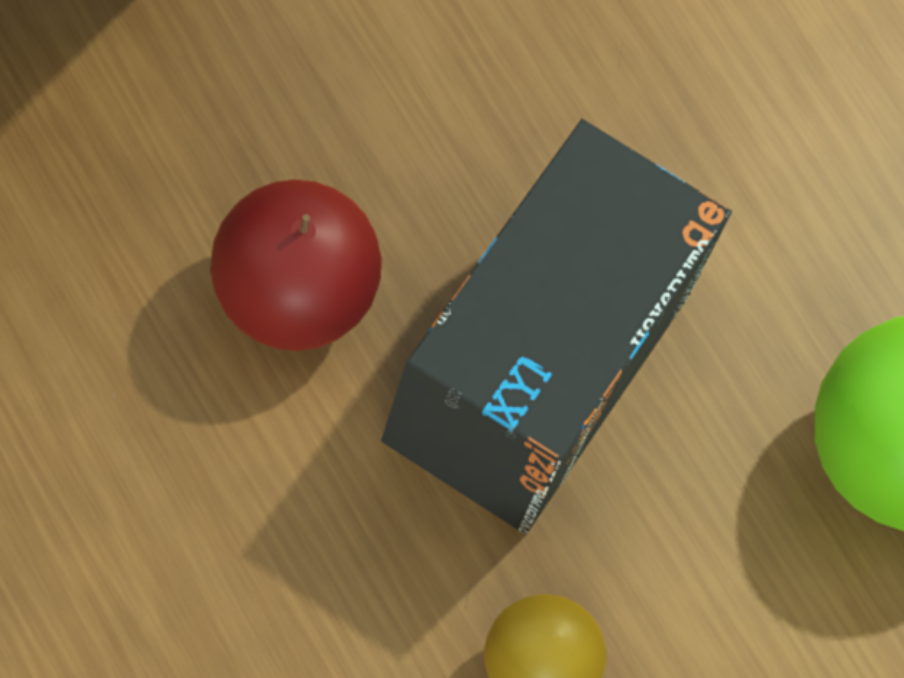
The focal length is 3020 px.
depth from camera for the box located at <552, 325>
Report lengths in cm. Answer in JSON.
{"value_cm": 105.4}
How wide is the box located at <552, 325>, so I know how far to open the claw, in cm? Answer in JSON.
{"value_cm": 6.7}
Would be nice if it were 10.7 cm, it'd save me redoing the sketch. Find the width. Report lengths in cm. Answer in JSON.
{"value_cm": 6.7}
